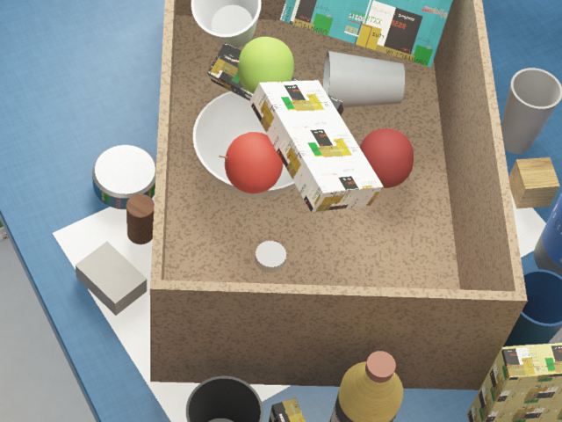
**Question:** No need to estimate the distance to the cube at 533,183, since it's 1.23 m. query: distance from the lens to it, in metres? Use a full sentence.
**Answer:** The range from the camera to the cube at 533,183 is 1.23 m.

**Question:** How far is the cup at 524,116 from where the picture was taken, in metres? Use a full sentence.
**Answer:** The distance from the camera to the cup at 524,116 is 1.24 m.

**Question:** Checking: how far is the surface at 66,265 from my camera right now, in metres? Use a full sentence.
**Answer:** The distance between the lens and the surface at 66,265 is 1.17 m.

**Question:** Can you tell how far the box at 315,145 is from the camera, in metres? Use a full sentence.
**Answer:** The z-distance from the camera to the box at 315,145 is 1.11 m.

